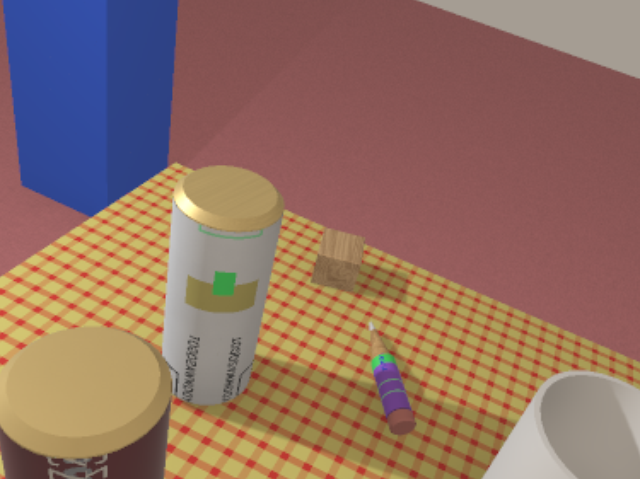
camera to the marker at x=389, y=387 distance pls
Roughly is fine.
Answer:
38 cm
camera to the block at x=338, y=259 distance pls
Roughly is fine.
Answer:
45 cm
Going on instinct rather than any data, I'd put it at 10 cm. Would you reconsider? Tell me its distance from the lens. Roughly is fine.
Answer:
45 cm
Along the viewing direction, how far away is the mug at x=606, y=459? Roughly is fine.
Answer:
32 cm
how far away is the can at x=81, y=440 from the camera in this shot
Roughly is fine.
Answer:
18 cm
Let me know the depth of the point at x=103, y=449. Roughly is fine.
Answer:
18 cm
